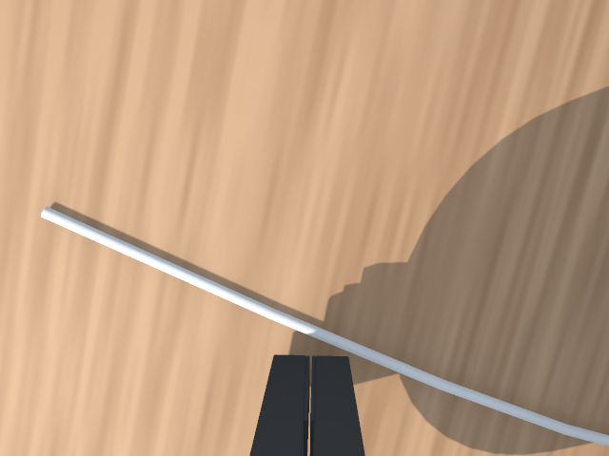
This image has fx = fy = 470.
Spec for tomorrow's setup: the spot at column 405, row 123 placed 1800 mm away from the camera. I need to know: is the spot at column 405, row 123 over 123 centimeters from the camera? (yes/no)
no

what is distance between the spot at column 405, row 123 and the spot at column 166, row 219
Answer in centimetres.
6.6 centimeters

